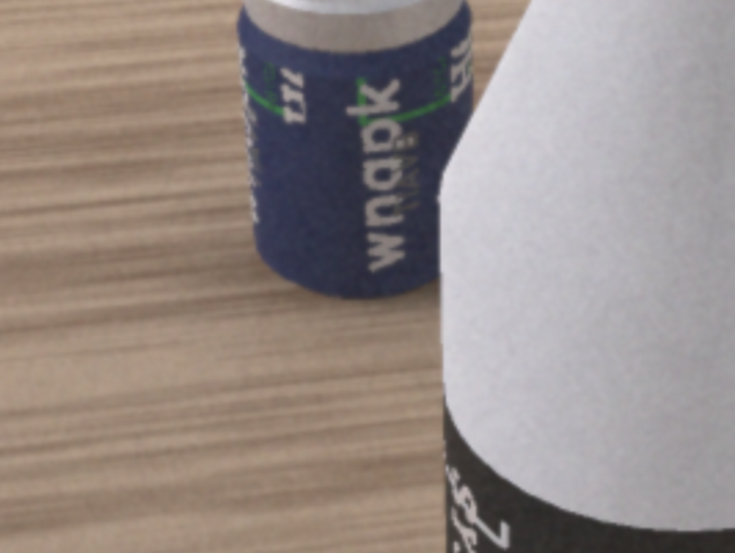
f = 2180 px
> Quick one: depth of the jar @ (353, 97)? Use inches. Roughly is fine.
23
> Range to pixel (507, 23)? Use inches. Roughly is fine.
30
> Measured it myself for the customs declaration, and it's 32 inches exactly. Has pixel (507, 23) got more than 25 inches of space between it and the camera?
yes
